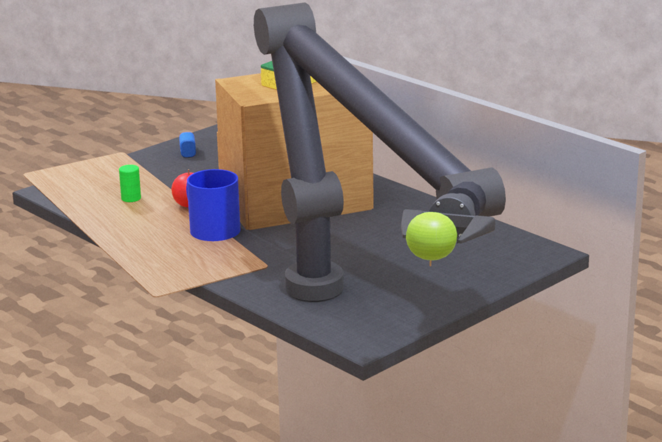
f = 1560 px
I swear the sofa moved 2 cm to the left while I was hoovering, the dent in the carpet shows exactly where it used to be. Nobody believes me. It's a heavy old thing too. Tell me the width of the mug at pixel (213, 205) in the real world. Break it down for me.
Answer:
Distance from the camera ≈ 275.4 cm
Edge pixels: (188, 206), (239, 204)
Size in the image = √((239 - 188)² + (206 - 204)²) = 51 px
Physical size = distance from the camera × size in the image / focal length = 275.4 × 51 / 1560 = 9.0 cm
